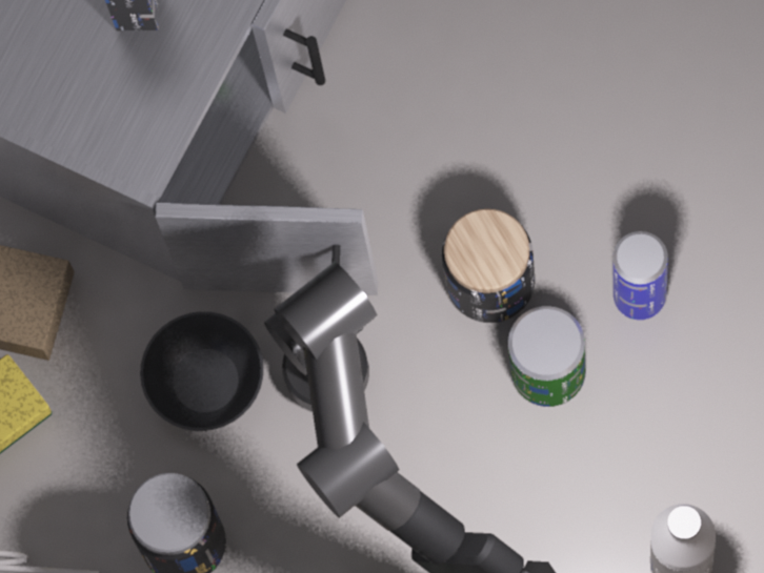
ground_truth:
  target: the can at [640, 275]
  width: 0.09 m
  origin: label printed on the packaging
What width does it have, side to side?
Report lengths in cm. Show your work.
Real size ≈ 9.0 cm (given)
Answer: 9.0 cm
